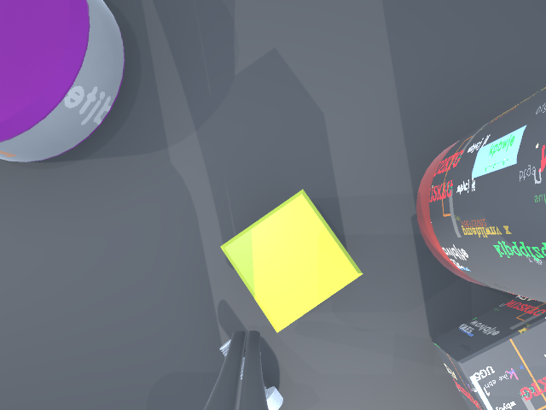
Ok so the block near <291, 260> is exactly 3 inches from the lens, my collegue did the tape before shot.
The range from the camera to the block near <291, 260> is 3 inches.
